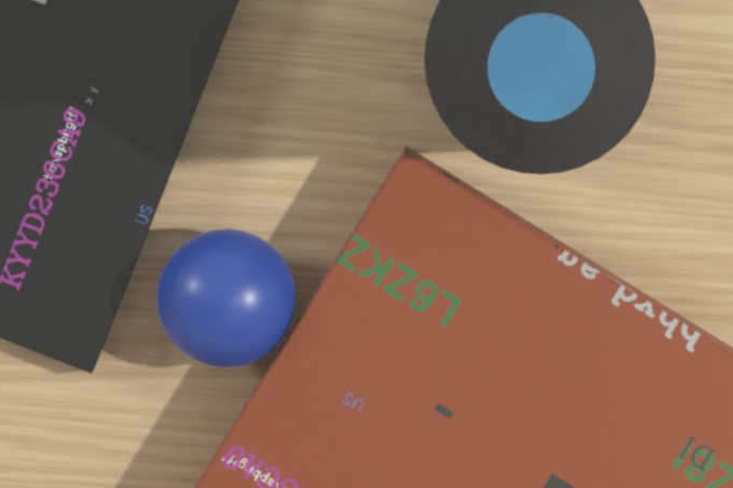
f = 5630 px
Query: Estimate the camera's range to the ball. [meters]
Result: 1.72
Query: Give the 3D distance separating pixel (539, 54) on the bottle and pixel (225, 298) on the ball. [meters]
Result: 0.19
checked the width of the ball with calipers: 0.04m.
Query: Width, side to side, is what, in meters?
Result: 0.04
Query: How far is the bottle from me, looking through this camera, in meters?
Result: 1.49
